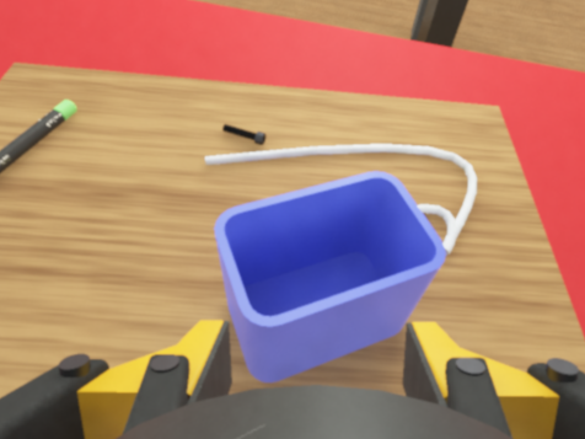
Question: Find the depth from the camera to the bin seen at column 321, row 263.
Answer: approximately 0.25m

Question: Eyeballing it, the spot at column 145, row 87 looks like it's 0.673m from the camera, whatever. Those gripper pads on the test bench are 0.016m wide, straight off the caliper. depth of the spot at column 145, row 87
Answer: approximately 0.347m

